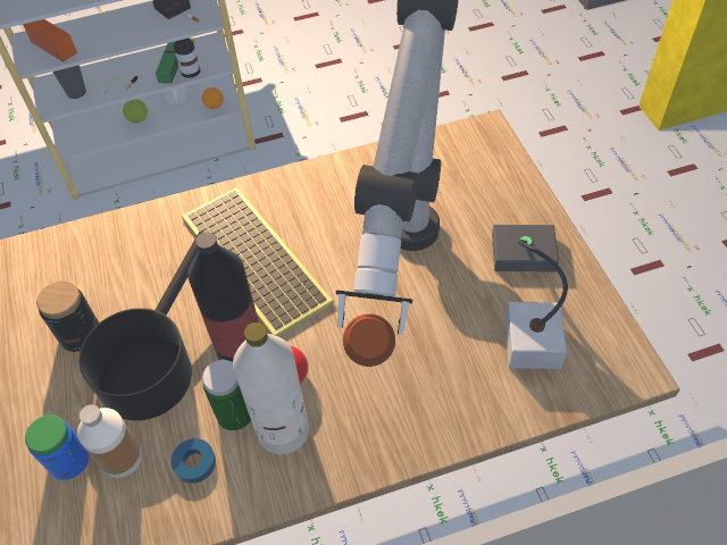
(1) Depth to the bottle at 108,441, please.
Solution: 46.4 in
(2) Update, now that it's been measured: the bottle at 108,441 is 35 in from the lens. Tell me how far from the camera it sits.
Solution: 35 in
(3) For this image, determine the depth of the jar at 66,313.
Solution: 39.3 in
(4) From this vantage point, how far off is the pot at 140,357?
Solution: 41.5 in
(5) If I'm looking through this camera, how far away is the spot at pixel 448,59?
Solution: 87.6 in
